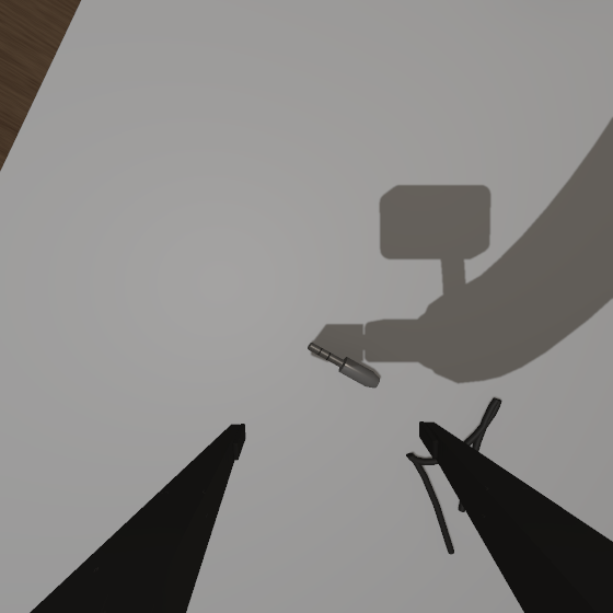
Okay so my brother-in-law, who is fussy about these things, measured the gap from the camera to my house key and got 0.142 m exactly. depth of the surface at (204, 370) 0.277 m
